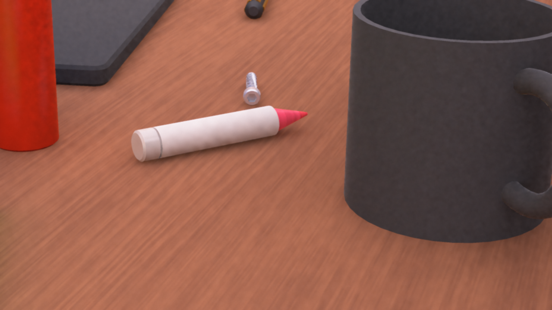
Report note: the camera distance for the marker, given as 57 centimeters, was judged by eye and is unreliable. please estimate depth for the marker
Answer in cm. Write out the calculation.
Actual span ≈ 1.4 cm
Edges: (216, 115), (222, 145)
Span in the image = √((222 − 216)² + (145 − 115)²) = 31 px
Focal length ≈ 1080 px
Depth = focal length × actual span ÷ span in the image = 1080 × 1.4 ÷ 31 = 48.8 cm
